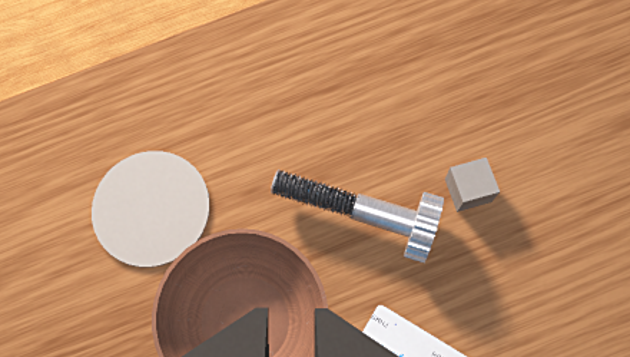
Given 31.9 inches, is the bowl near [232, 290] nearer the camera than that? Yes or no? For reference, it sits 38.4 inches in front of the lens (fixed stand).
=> No
